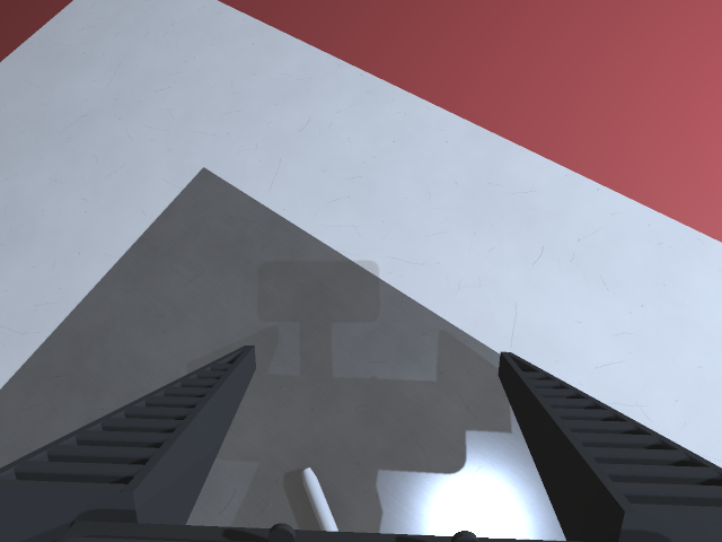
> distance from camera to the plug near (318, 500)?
26.7 centimetres
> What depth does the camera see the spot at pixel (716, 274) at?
29.4 centimetres
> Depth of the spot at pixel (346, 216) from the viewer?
34.8 centimetres
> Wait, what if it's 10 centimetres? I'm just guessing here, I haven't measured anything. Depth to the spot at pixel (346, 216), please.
34.8 centimetres
